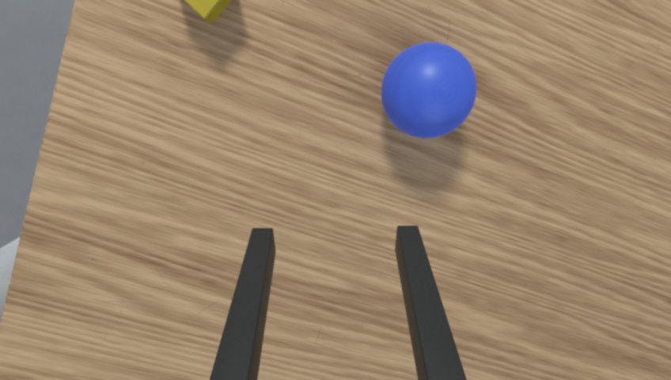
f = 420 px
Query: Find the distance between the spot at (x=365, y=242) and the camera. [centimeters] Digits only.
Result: 30.6
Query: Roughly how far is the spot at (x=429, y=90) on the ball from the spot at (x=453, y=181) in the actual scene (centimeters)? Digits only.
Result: 9.5
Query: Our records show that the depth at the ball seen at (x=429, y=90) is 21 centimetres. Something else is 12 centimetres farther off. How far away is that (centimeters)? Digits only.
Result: 33
